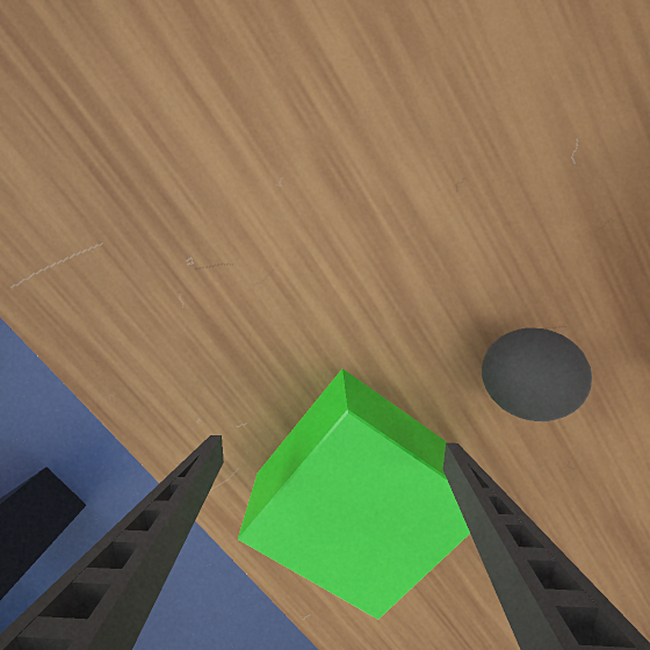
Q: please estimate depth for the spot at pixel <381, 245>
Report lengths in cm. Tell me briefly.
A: Depth: 14.7 centimeters.
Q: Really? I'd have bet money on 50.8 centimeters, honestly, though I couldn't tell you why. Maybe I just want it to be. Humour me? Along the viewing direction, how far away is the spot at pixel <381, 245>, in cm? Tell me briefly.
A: Approximately 14.7 centimeters.
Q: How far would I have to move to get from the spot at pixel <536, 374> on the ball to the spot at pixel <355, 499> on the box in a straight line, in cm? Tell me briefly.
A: Around 8.6 centimeters, point to point.
